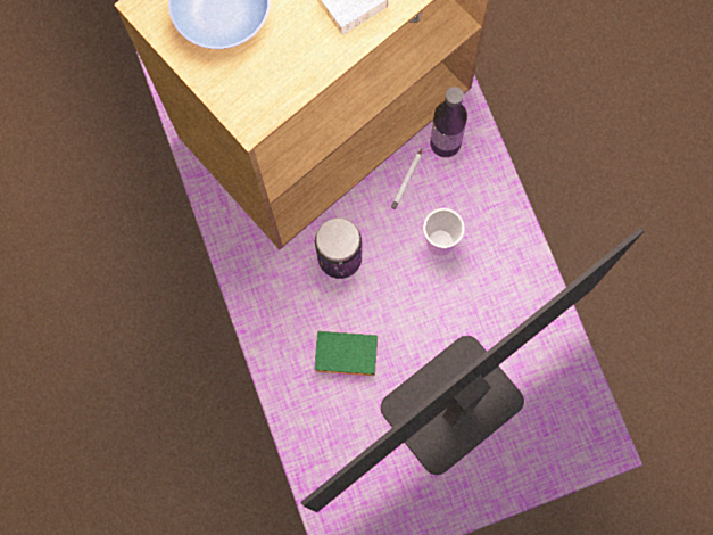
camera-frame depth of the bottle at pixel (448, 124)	6.3 ft
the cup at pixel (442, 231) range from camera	6.7 ft
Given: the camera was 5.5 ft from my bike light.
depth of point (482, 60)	9.9 ft
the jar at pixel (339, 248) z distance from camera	6.2 ft
